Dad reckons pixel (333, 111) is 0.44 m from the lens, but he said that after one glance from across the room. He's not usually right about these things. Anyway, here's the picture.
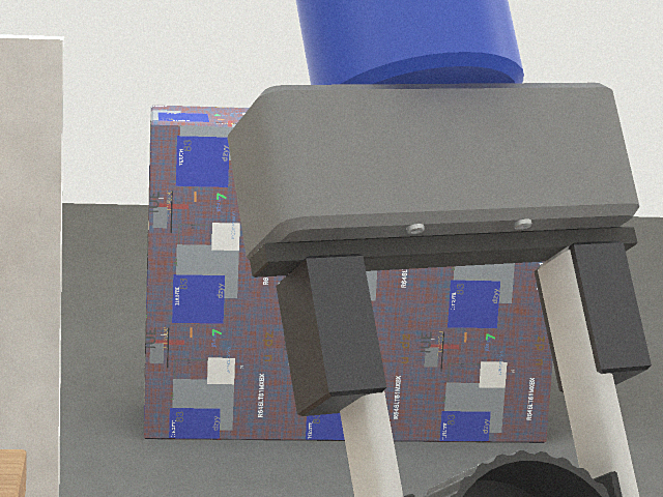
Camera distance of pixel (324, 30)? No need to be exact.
Approx. 0.48 m.
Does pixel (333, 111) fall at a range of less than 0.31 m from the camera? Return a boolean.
False
